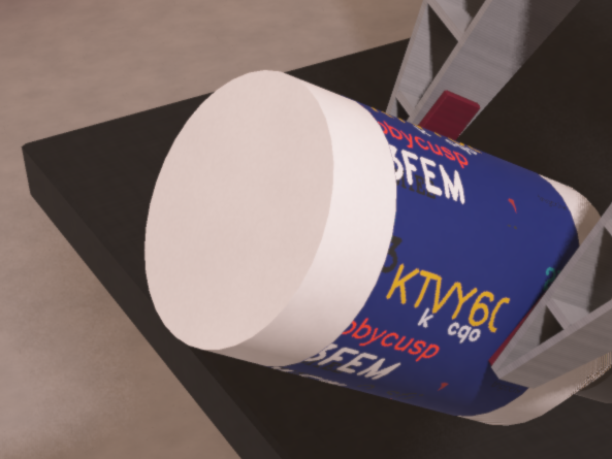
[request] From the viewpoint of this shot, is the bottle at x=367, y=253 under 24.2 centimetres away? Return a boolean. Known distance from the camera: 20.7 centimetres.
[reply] true
